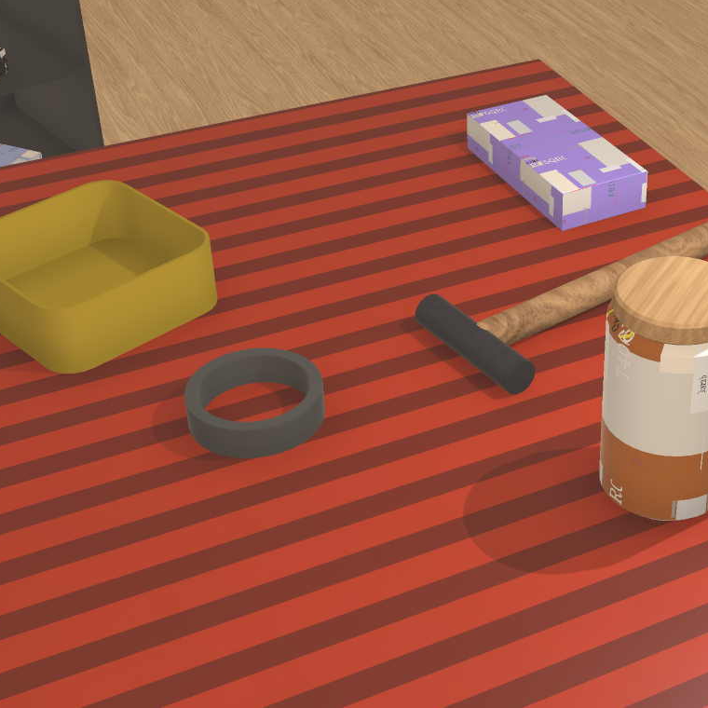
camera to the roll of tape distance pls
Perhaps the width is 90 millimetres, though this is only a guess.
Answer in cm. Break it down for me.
Real size ~ 9.0 cm
Endpoints: (186, 412), (322, 393)
Size in pixels = sqrt((322 - 186)**2 + (412 - 393)**2) = 137 px
Focal length ~ 1410 px
Distance = focal length * real size / size in pixels = 1410 * 9.0 / 137 = 92.6 cm
